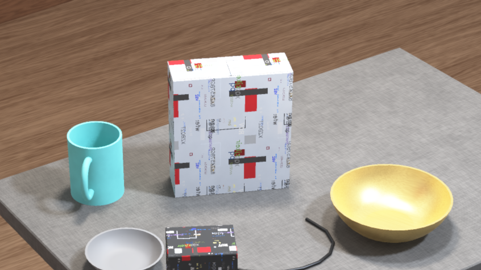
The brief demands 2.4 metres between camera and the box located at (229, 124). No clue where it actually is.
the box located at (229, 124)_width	0.18 metres
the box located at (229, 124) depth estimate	1.93 metres
